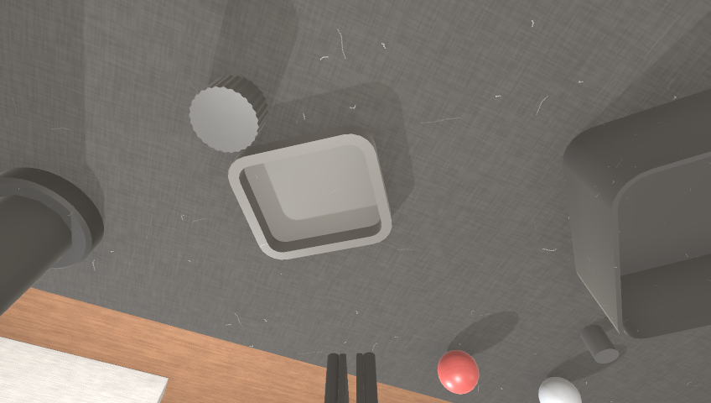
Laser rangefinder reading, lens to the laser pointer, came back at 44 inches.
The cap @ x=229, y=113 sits 9.5 inches from the camera.
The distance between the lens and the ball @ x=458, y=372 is 14.6 inches.
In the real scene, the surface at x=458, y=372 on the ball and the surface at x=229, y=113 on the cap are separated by 12.5 inches, point to point.
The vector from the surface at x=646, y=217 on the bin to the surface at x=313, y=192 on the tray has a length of 10.8 inches.
